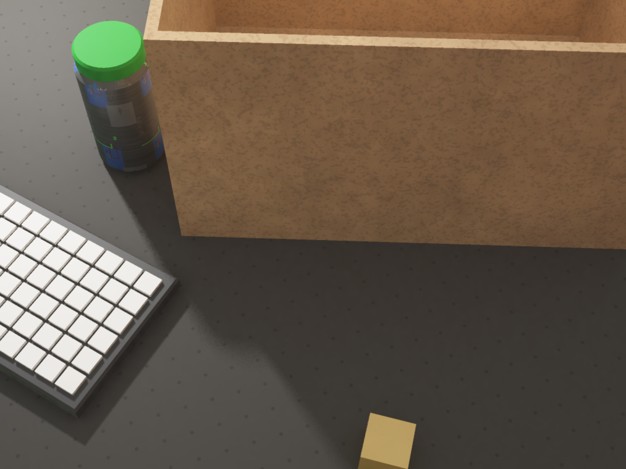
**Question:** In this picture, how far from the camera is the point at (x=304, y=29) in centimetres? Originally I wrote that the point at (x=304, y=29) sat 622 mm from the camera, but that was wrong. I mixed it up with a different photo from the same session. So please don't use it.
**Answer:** 82.3 cm

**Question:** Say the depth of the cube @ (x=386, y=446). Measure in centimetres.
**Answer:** 55.7 cm

